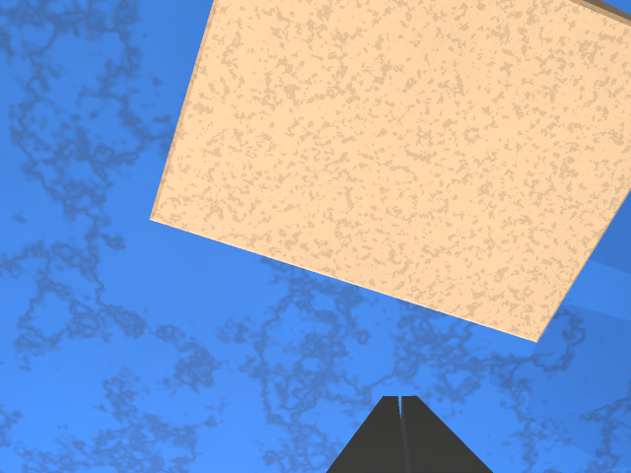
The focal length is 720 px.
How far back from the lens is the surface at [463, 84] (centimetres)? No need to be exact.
Approx. 12 centimeters.
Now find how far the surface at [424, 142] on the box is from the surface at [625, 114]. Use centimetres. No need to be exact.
Approx. 4 centimeters.
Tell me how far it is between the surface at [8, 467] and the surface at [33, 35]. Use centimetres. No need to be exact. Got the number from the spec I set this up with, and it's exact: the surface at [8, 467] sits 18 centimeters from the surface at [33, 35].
18 centimeters.
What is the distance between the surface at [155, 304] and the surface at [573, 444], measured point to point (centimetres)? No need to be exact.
Approx. 18 centimeters.
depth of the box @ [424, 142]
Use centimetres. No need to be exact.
Approx. 13 centimeters.
